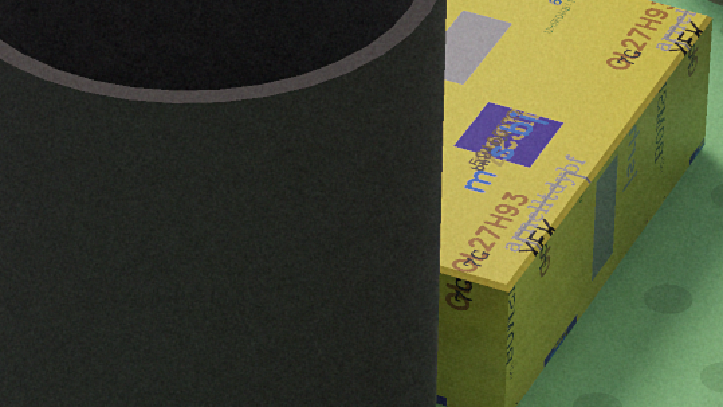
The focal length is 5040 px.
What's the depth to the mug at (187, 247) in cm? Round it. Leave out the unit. 71
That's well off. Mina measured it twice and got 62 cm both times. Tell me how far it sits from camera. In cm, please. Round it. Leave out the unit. 62
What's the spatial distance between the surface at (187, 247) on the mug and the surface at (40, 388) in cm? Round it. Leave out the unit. 3
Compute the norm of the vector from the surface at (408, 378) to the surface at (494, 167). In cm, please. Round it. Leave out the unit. 7
